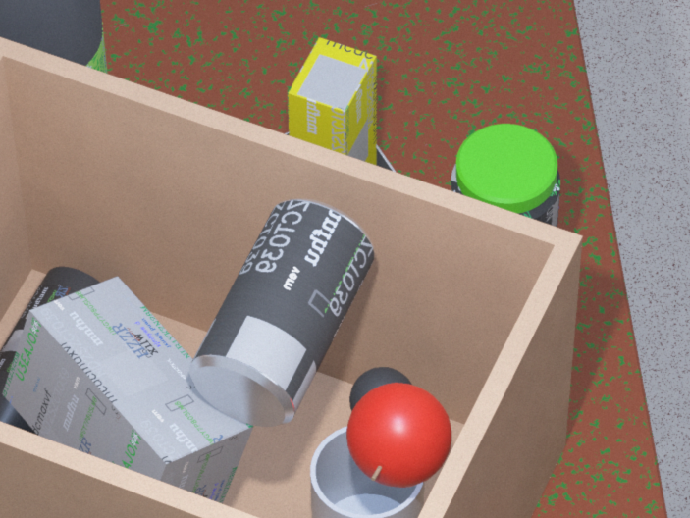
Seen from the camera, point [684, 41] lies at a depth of 11.3 ft.
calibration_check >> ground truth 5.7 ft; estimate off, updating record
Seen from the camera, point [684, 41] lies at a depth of 5.7 ft.
